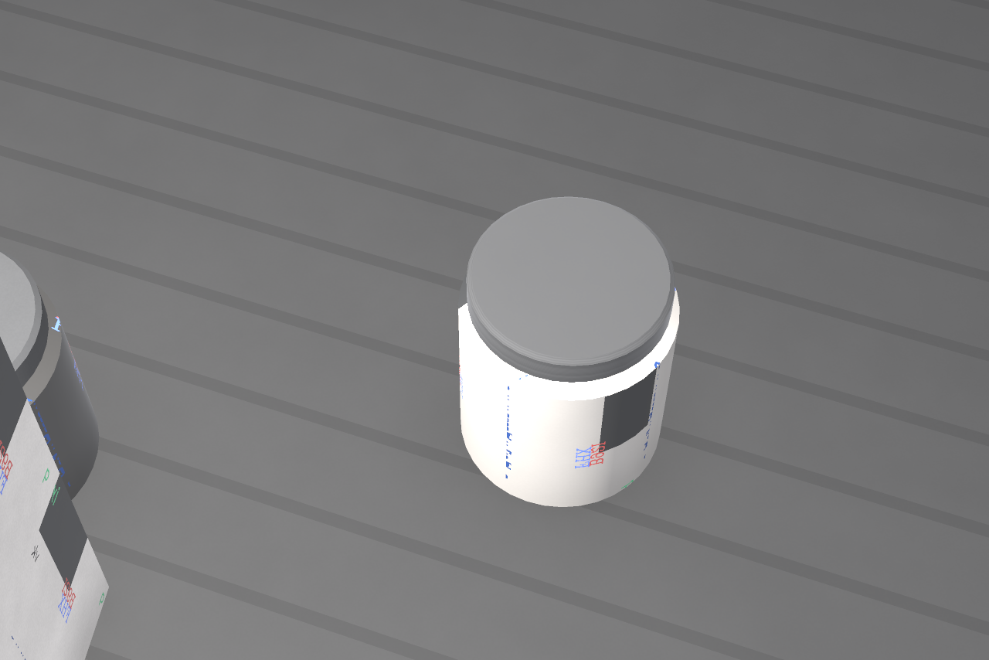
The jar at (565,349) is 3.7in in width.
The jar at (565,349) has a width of 3.7in.
